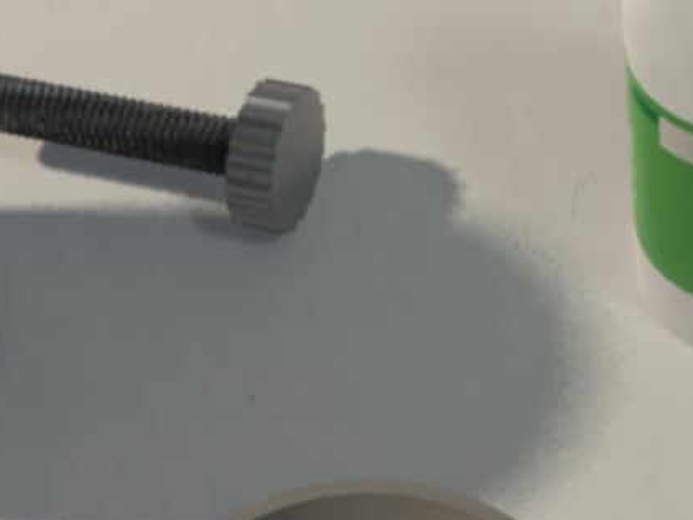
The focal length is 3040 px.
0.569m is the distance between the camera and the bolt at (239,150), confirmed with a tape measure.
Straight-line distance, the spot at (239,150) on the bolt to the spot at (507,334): 0.061m.
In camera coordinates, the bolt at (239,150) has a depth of 0.569m.
